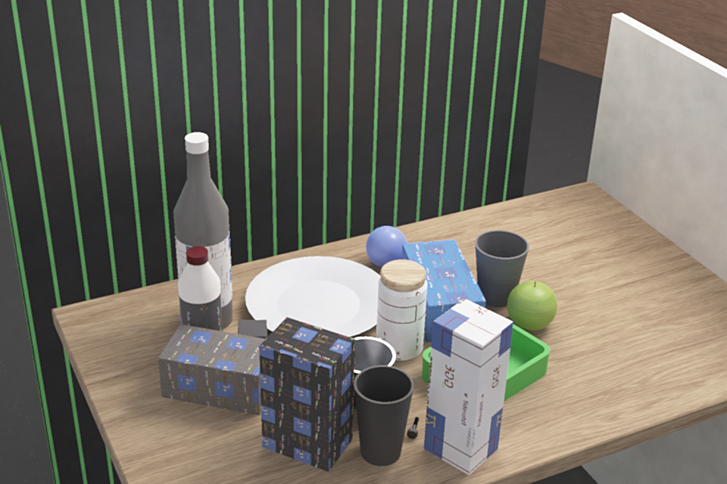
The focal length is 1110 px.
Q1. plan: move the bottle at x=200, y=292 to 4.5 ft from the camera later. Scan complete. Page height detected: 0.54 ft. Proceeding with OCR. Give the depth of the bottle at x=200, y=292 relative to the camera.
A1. 5 ft

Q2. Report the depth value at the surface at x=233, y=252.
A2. 6.7 ft

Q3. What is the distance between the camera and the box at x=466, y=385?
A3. 4.3 ft

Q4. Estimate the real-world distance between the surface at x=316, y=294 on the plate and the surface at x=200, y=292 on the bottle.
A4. 0.8 ft

